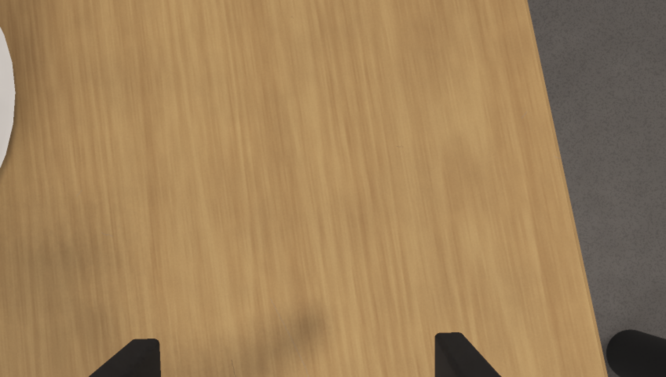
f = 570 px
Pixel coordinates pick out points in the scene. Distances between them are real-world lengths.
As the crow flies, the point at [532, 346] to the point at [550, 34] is 99.4 centimeters.
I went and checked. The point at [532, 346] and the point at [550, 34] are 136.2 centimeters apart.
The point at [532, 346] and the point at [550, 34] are 136.2 centimeters apart.
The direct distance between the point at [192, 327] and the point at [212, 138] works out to 12.3 centimeters.
